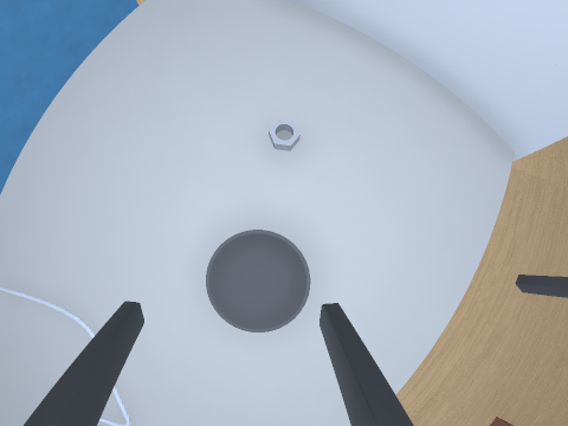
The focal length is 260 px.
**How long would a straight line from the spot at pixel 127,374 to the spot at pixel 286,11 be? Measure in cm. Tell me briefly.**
Around 47.6 cm, point to point.

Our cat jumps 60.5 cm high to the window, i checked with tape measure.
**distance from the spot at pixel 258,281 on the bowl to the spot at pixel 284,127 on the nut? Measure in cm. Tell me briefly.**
Estimated: 14.3 cm.

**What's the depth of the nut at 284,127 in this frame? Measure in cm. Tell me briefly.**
Approximately 23.8 cm.

